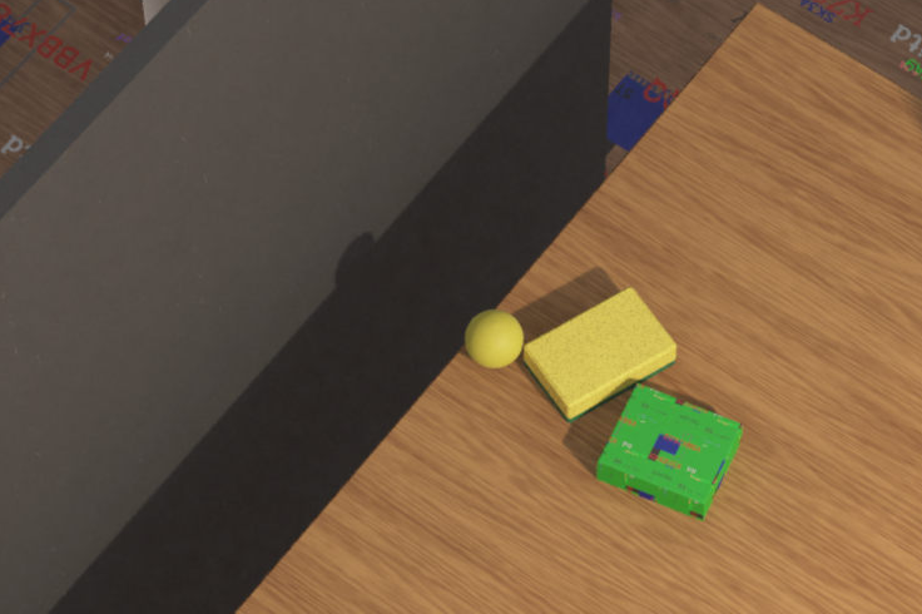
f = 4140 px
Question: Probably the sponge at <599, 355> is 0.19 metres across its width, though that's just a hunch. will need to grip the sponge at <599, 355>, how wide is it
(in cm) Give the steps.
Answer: Distance from the camera ≈ 302.3 cm
Endpoints: (577, 315), (622, 393)
Span in the image = √((622 - 577)² + (393 - 315)²) = 90 px
True span = distance from the camera × span in the image / focal length = 302.3 × 90 / 4140 = 6.6 cm
